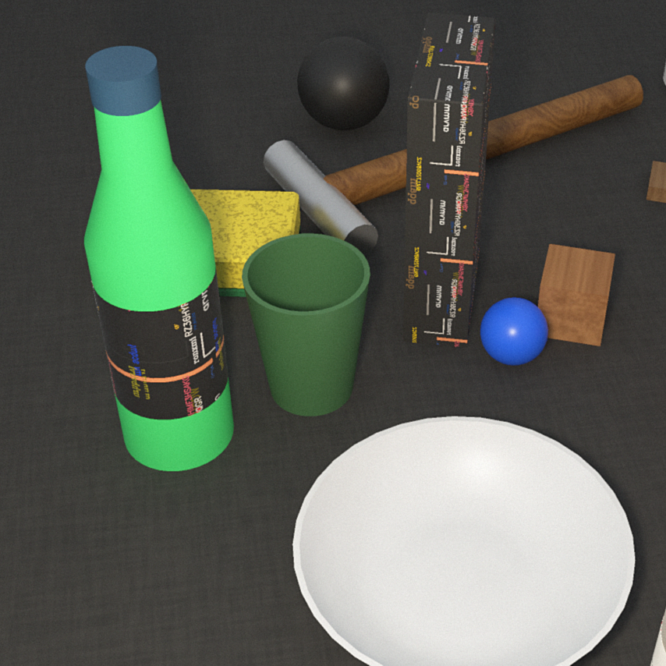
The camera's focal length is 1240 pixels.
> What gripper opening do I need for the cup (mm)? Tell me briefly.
Maybe 60 mm.
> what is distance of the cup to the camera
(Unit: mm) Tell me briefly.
Close to 652 mm.
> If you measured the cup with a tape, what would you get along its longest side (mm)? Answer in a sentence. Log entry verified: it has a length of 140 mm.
It's 140 mm long.
